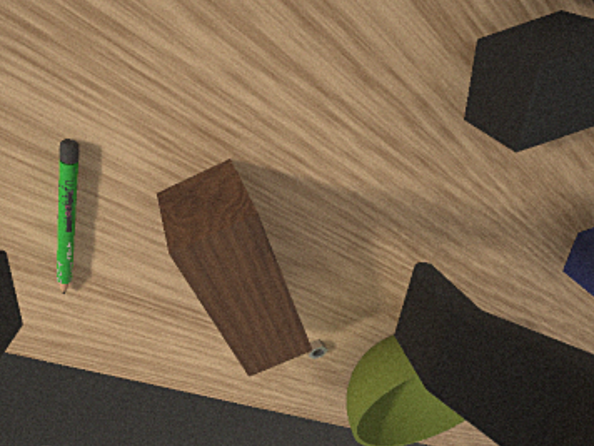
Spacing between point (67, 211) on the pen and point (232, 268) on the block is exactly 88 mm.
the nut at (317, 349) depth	356 mm
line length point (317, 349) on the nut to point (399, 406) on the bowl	118 mm
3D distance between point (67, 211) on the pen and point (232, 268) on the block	88 mm
